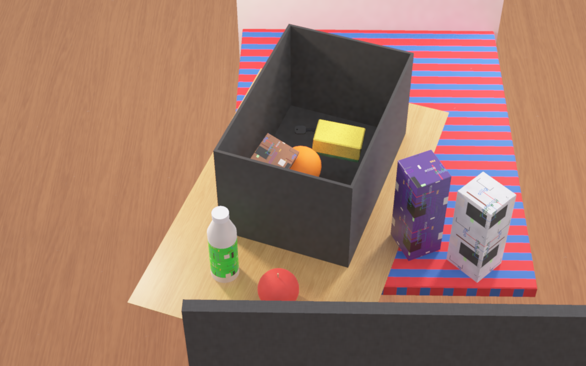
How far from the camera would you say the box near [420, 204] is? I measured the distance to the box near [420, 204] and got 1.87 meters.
1.87 meters

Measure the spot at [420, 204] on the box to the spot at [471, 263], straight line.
around 0.16 meters

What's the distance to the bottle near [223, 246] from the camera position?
around 1.87 meters

